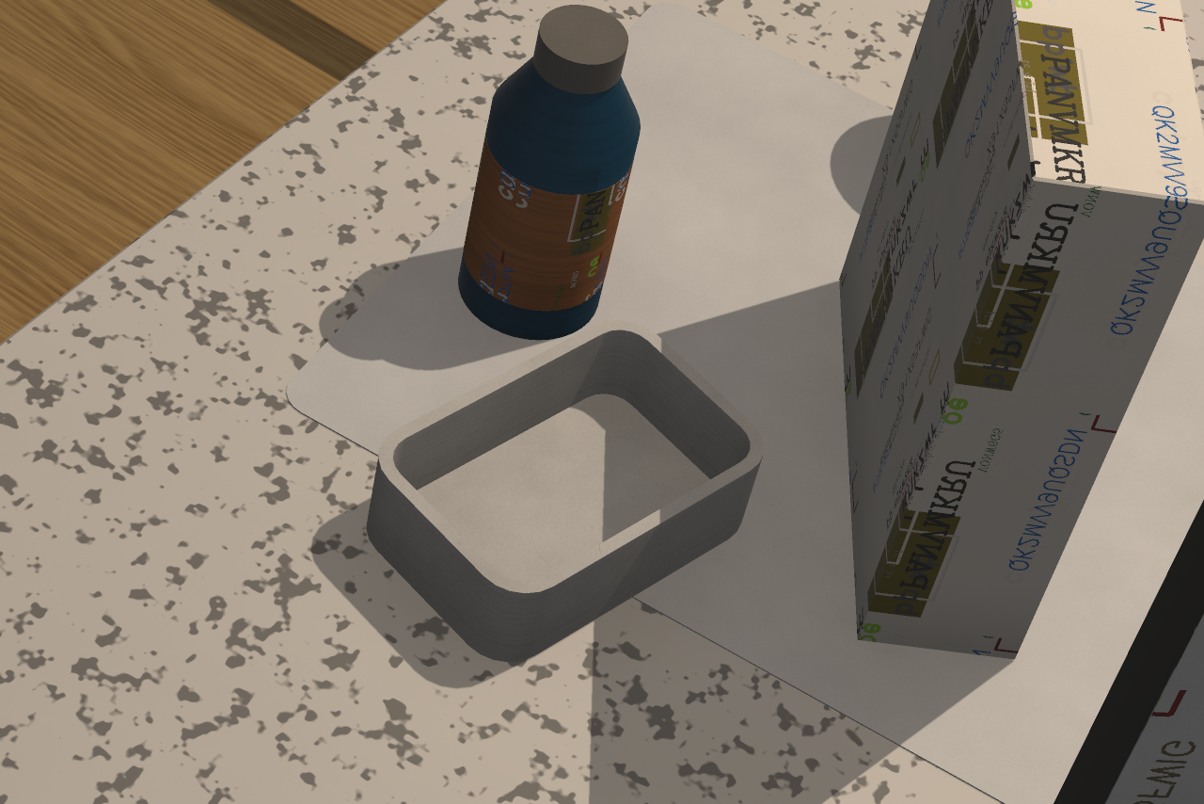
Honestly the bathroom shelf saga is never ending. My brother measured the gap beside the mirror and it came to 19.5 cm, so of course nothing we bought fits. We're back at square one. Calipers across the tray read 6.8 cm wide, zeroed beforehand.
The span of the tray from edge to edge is 6.8 cm.
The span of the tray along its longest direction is 9.8 cm.
